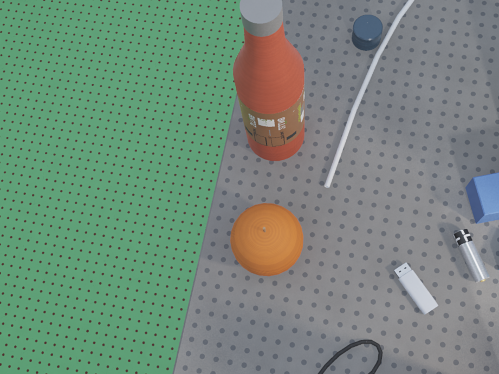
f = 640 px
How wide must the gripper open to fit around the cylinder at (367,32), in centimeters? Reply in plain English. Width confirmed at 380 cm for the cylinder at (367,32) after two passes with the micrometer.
Roughly 3 cm. The 380 cm figure must have the wrong number or unit.
